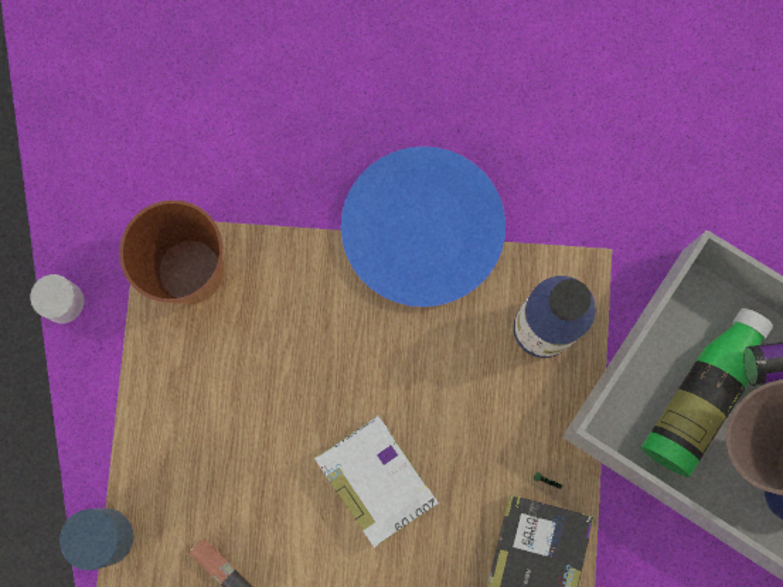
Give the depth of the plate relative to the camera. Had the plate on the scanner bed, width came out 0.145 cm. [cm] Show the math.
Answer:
0.145 cm can't be right, so I'll go by the picture.
Physical span ≈ 14.5 cm
Edges: (341, 226), (504, 226)
Apparent span = 504 − 341 = 163 px
Focal length ≈ 1080 px
Depth = focal length × physical span / apparent span = 1080 × 14.5 / 163 = 96.1 cm
